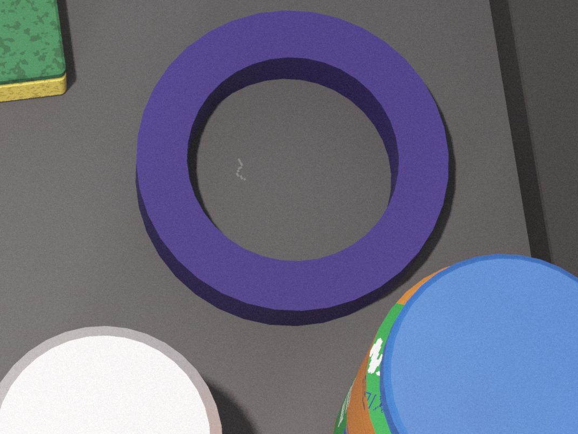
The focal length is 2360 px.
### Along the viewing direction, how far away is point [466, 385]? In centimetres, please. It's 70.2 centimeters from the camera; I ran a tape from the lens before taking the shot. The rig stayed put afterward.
70.2 centimeters

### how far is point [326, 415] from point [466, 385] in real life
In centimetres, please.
14.8 centimeters

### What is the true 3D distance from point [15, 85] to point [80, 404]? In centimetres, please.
16.5 centimeters

